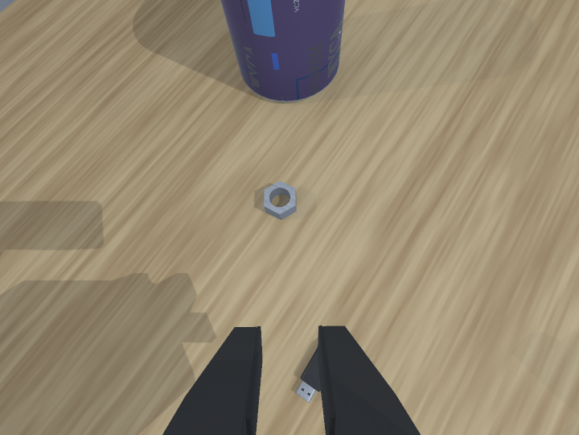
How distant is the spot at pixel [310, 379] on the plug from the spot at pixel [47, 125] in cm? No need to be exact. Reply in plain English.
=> The straight-line distance between the spot at pixel [310, 379] on the plug and the spot at pixel [47, 125] is 26 centimetres.
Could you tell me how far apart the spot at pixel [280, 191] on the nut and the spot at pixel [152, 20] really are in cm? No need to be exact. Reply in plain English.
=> Measured point to point, the spot at pixel [280, 191] on the nut and the spot at pixel [152, 20] are 20 centimetres apart.
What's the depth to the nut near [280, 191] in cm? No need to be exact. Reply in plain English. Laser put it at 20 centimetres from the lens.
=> The z-distance from the camera to the nut near [280, 191] is 20 centimetres.
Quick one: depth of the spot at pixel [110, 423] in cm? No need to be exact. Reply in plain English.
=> In camera coordinates, the spot at pixel [110, 423] has a depth of 17 centimetres.
